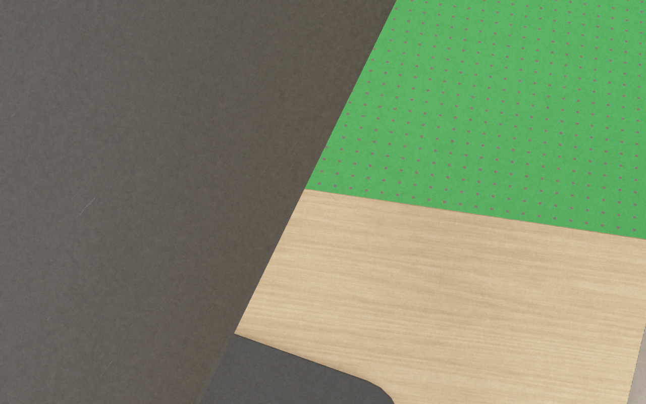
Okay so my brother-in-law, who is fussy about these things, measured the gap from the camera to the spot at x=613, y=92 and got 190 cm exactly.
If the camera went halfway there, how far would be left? 95 cm
